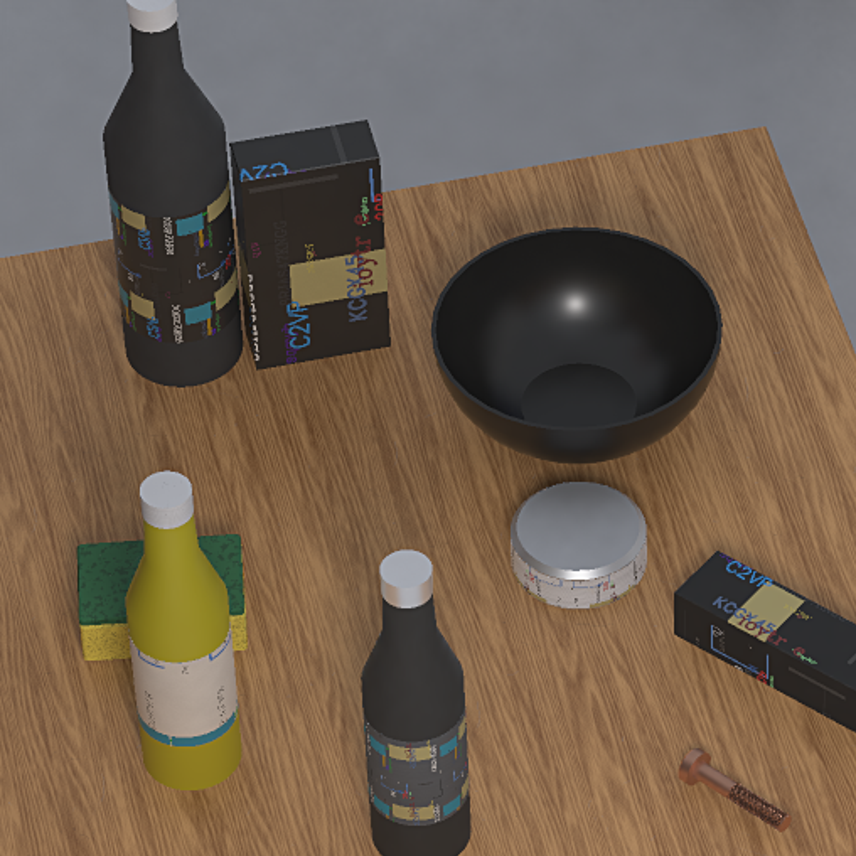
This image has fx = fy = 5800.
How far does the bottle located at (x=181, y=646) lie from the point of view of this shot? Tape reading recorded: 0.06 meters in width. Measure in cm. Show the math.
Real span = 6.0 cm, as given
Endpoints: (130, 636), (229, 625)
Span in pixels = √((229 - 130)² + (636 - 625)²) = 100 px
Depth = focal length × real span / span in pixels = 5800 × 6.0 / 100 = 348.0 cm
